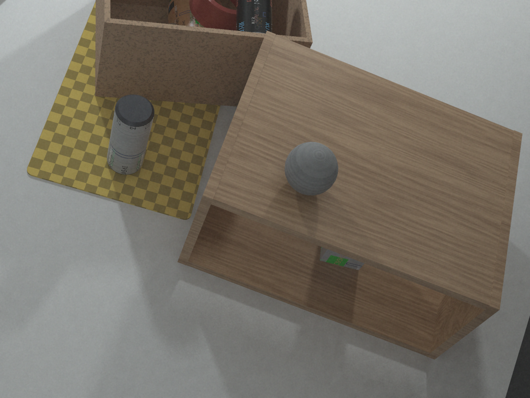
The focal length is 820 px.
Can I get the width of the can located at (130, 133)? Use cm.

The width across the can located at (130, 133) works out to 5.1cm.

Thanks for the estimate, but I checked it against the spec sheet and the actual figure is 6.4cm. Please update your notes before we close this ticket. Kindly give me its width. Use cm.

The true width of the can located at (130, 133) is 6.4cm.

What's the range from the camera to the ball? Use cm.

The camera sees the ball at a depth of 123.5cm.

